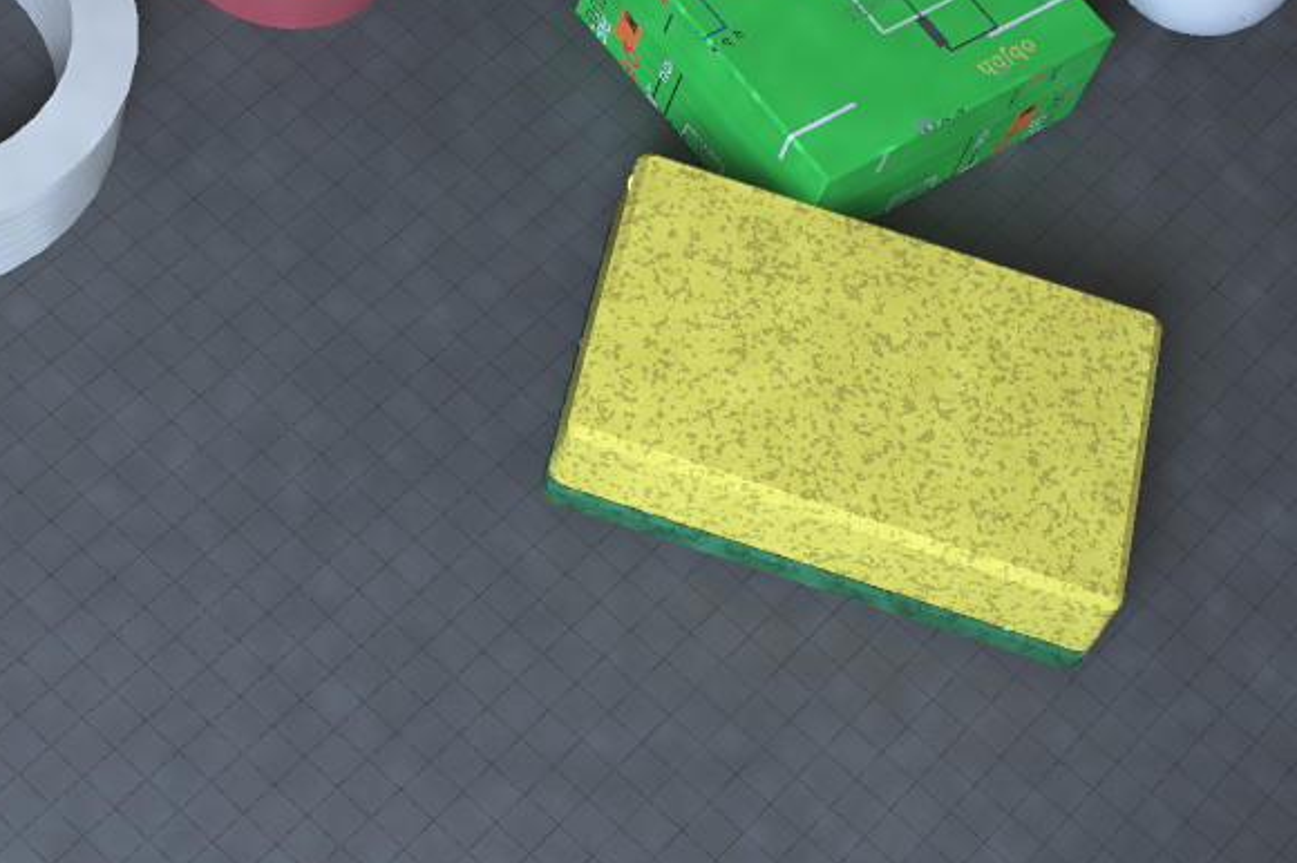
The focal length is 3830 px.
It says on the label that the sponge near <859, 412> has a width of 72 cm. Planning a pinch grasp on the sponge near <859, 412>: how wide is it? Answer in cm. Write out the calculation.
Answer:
72 cm can't be right, so I'll go by the picture.
Depth ~ 73.5 cm
Opposite edges: (810, 584), (921, 239)
Apparent size = sqrt((921 - 810)**2 + (584 - 239)**2) = 362 px
Physical size = depth * apparent size / focal length = 73.5 * 362 / 3830 = 6.9 cm
